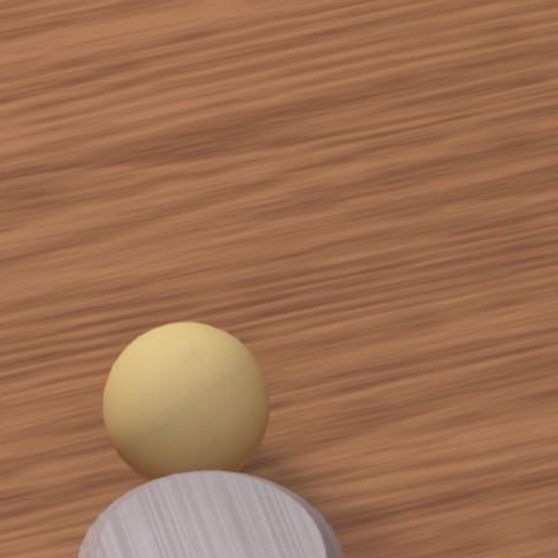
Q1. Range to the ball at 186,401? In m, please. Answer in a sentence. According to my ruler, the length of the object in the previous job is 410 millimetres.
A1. I'd say 0.987m.

